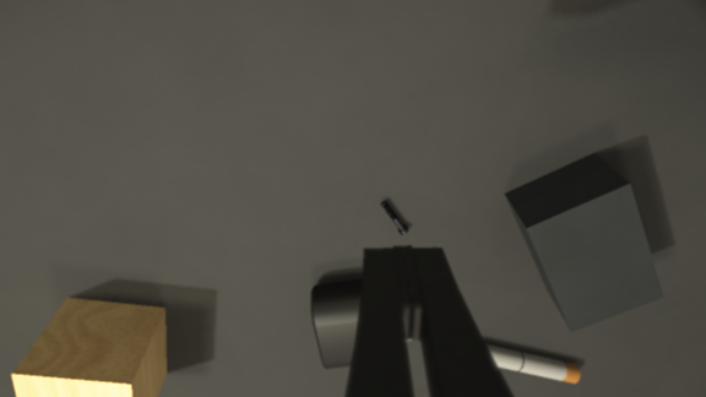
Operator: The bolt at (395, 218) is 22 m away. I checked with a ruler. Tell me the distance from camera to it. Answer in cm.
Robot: Roughly 22.3 cm. The 22 m figure must have the wrong number or unit.
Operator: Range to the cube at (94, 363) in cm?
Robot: 21.3 cm
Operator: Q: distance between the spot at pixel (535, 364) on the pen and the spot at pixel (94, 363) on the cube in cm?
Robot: 21.7 cm
